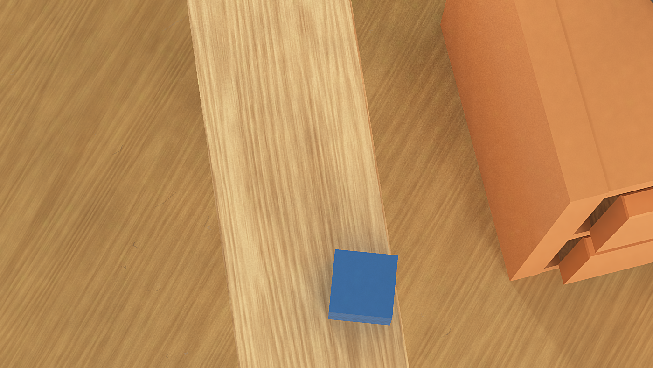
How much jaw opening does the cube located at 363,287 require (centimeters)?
2.9
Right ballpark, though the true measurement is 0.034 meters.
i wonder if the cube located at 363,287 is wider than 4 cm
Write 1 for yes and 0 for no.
0
